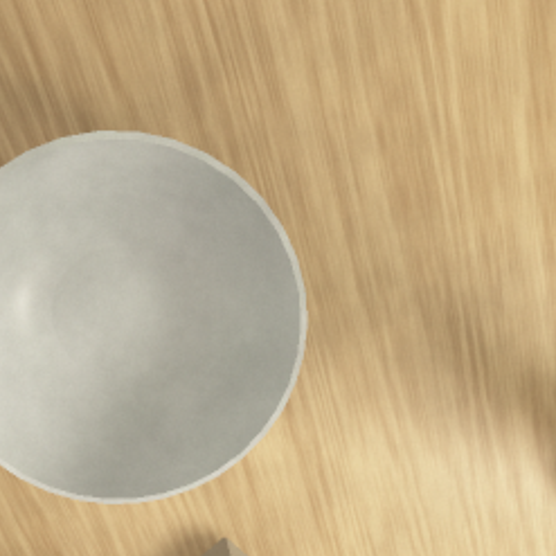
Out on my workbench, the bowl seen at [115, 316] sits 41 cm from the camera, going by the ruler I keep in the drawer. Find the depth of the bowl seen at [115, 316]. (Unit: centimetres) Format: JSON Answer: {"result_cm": 41}
